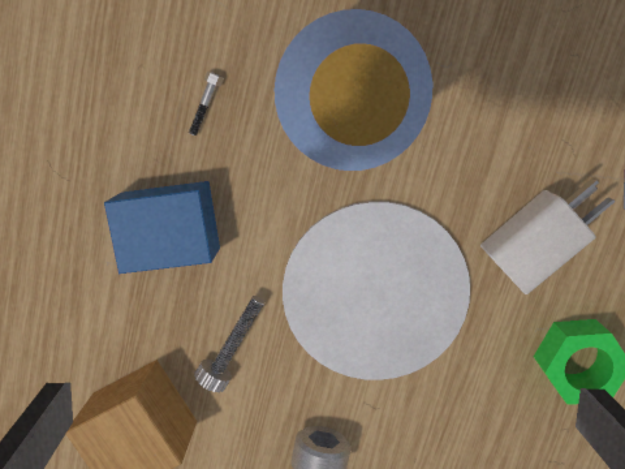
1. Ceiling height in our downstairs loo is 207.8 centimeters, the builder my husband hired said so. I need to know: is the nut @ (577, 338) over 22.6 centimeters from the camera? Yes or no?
yes
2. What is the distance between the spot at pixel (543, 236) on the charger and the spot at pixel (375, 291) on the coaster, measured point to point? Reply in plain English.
In the real scene, the spot at pixel (543, 236) on the charger and the spot at pixel (375, 291) on the coaster are separated by 8.9 centimeters, point to point.
